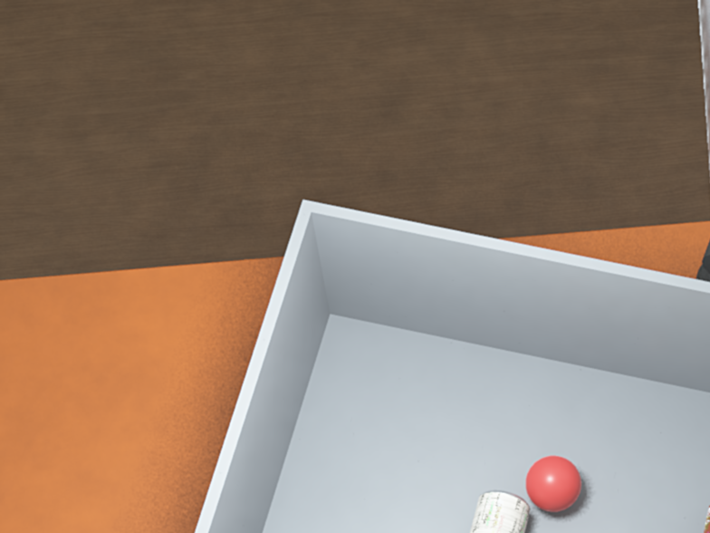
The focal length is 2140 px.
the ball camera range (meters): 2.14
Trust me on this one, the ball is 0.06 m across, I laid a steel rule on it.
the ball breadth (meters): 0.06
